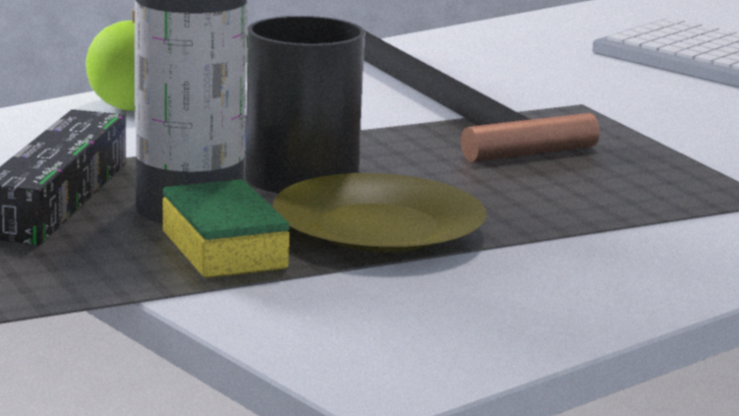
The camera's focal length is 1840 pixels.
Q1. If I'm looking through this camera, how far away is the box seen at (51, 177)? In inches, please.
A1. 48.4

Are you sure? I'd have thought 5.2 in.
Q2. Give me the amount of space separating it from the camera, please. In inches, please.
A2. 48.4

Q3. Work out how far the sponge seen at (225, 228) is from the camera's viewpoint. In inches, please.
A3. 46.1

